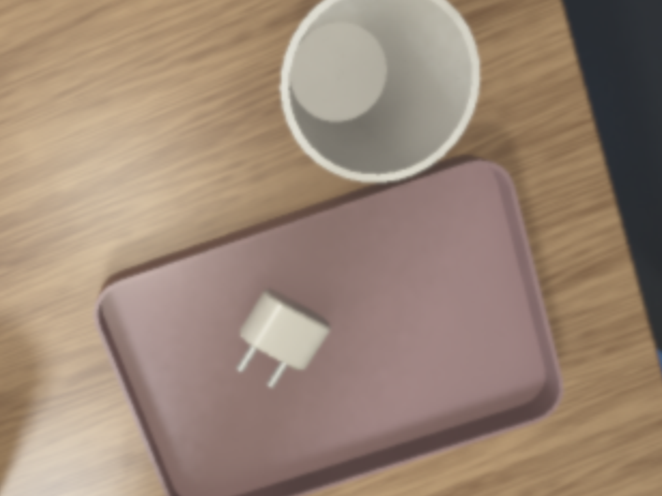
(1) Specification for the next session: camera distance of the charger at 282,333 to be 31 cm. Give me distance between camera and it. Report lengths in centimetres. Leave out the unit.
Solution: 41
